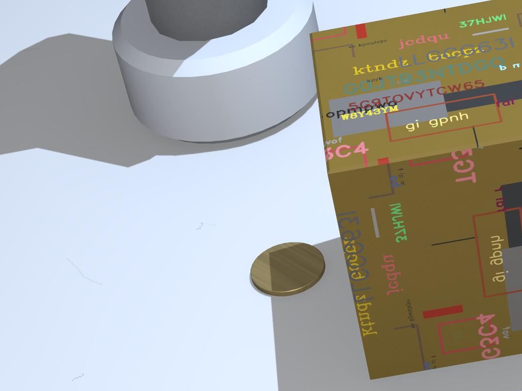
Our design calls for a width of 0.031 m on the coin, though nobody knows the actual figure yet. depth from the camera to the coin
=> 0.539 m
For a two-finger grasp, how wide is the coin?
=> 0.023 m
